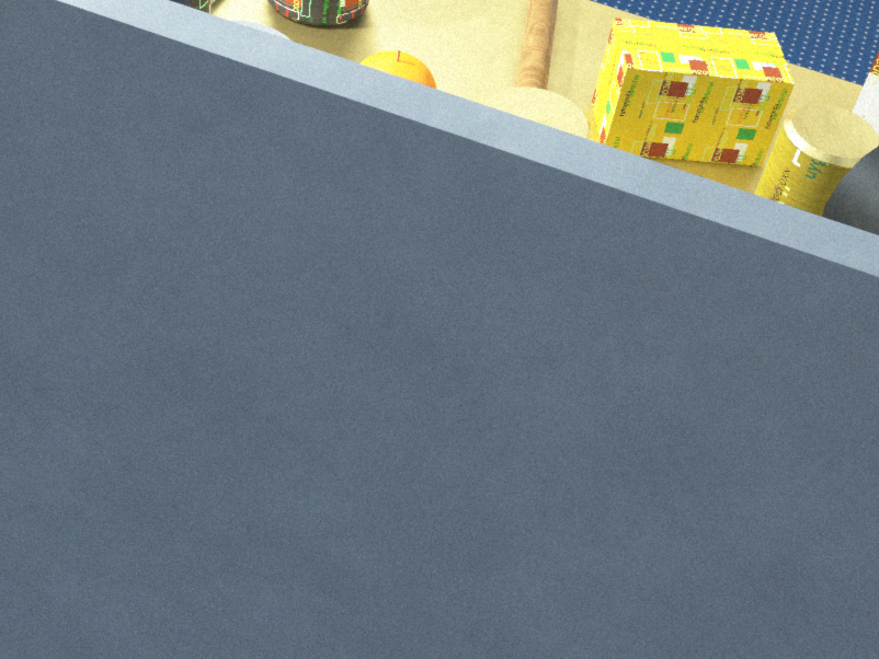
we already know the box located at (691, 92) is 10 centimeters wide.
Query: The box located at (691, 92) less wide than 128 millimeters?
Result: Yes
